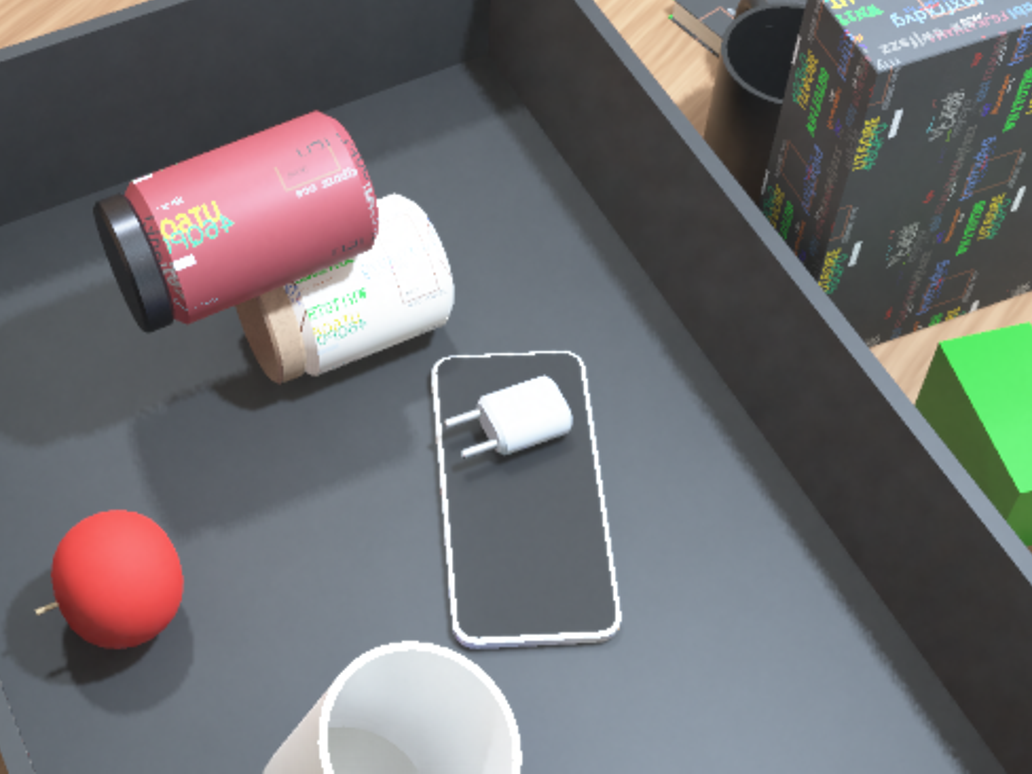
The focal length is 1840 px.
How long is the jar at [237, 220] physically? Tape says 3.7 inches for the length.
3.7 inches
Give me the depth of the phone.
26.5 inches
